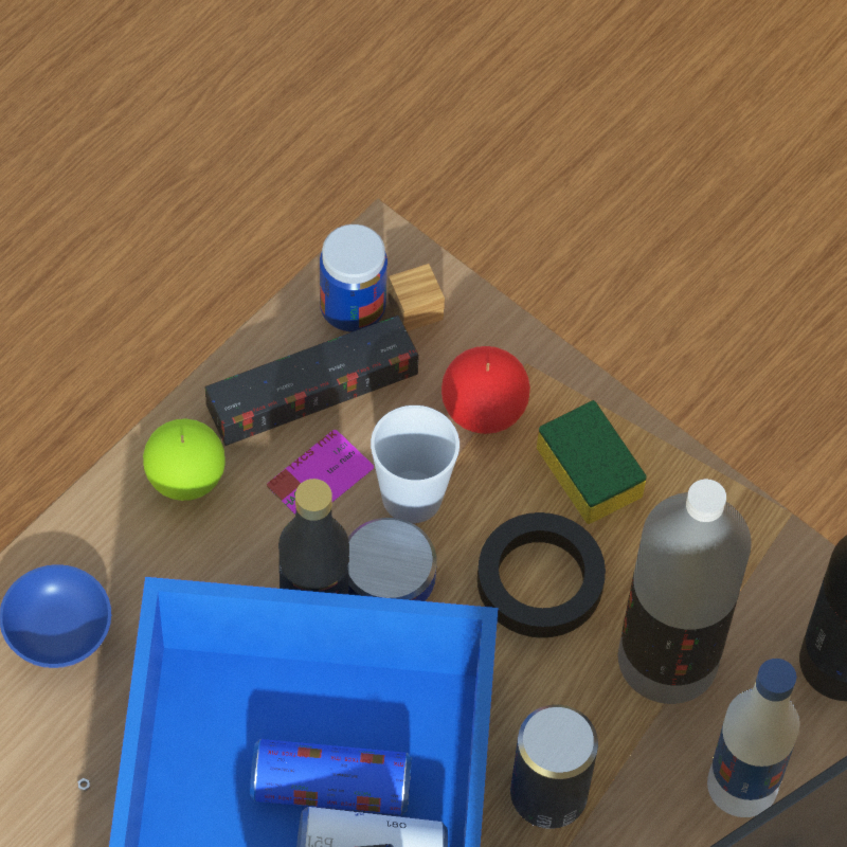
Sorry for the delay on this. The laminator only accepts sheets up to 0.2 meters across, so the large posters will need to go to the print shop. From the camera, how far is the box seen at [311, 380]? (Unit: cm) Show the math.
Physical size ≈ 19.8 cm
Edges: (211, 417), (412, 342)
Apparent size = √((412 − 211)² + (417 − 342)²) = 215 px
Focal length ≈ 3110 px
Depth = focal length × physical size / apparent size = 3110 × 19.8 / 215 = 286.4 cm
